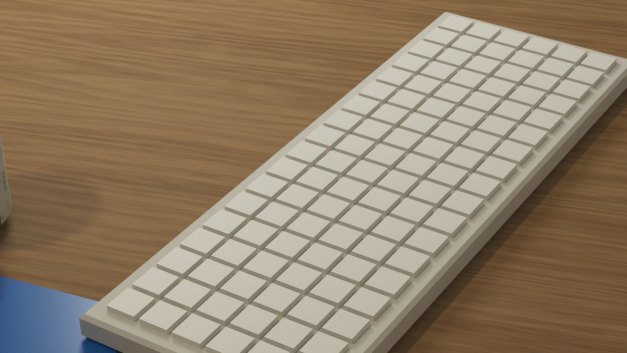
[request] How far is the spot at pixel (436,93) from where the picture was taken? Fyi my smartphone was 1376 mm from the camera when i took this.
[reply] Measured from the camera, the spot at pixel (436,93) is 856 mm away.
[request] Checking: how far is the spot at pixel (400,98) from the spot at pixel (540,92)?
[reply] A string stretched from the spot at pixel (400,98) to the spot at pixel (540,92) would measure 80 mm.
